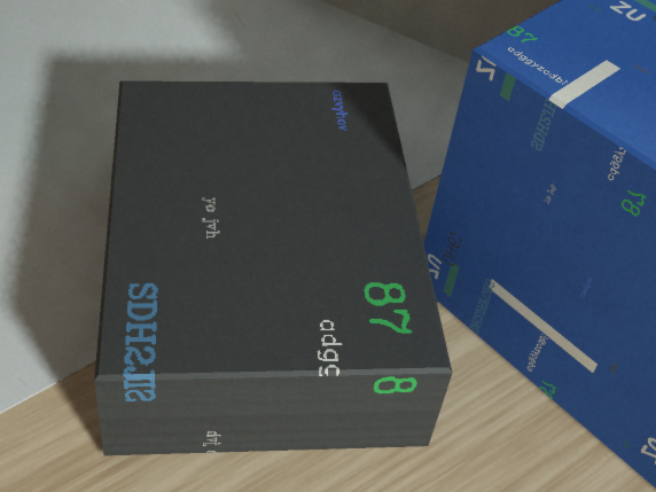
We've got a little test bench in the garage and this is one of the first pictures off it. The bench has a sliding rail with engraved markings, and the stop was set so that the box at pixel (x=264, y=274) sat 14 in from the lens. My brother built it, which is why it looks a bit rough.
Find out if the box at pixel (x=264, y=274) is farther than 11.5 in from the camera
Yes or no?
yes
